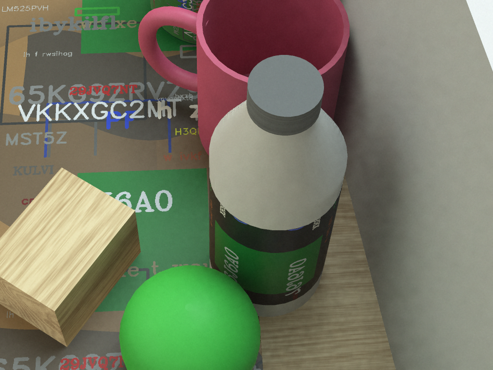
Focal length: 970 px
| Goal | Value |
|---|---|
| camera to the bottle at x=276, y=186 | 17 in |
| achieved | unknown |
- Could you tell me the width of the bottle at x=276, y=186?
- About 2.3 in.
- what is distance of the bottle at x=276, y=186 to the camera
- About 15.7 in.
